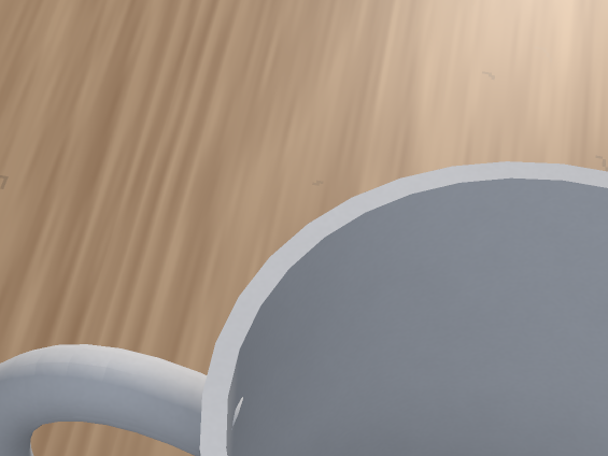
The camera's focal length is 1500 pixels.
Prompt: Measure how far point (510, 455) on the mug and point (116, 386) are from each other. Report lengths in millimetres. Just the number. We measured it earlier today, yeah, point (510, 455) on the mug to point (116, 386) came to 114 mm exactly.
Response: 114

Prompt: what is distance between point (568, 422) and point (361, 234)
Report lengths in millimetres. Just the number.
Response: 81

